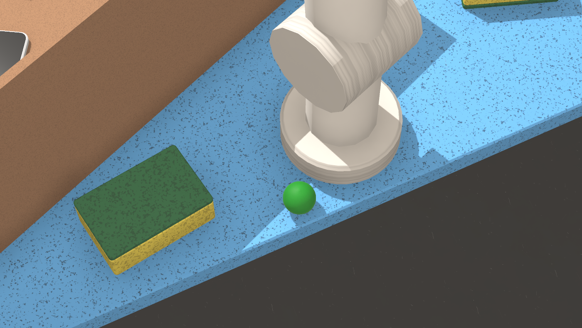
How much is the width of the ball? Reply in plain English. Maybe 3.2 cm.
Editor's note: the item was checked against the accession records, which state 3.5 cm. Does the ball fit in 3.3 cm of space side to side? No
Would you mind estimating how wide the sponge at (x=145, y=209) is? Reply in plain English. 9.1 cm wide.
